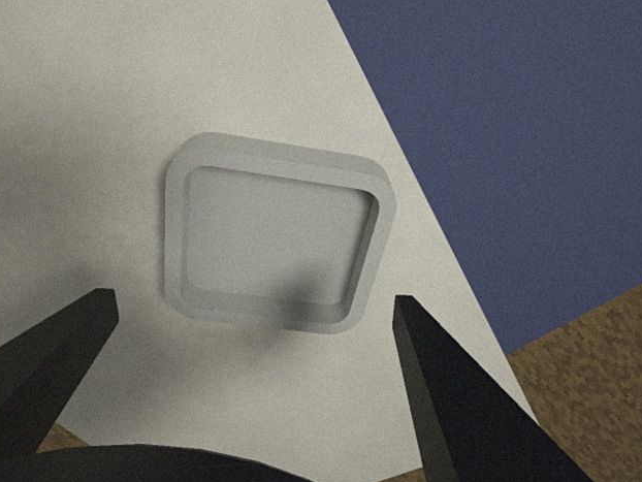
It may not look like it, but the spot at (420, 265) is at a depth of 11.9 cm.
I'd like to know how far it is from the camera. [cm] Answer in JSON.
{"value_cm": 11.9}
